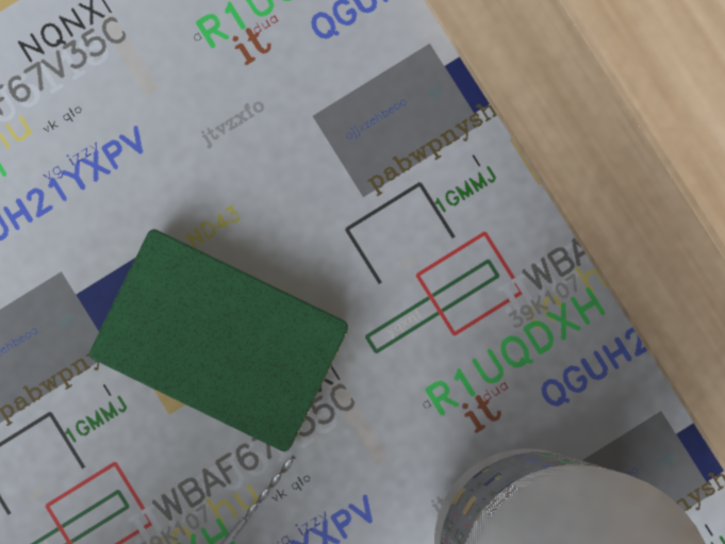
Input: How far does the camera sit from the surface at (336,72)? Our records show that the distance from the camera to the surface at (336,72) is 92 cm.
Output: 92 cm
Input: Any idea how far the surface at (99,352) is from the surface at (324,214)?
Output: 13.5 cm
